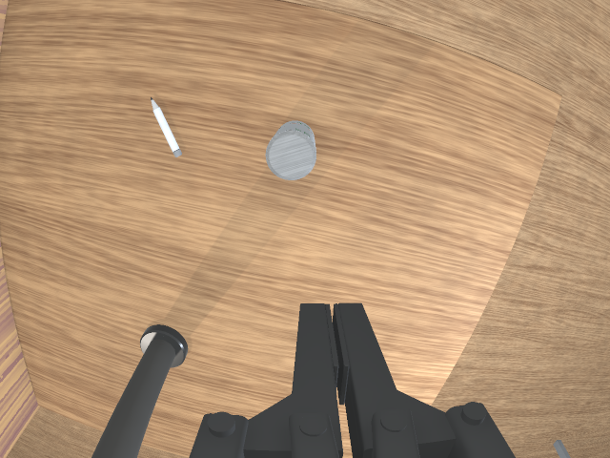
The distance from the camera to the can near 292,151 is 375 mm.
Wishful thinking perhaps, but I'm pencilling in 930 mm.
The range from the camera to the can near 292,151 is 375 mm.
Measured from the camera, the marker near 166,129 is 485 mm away.
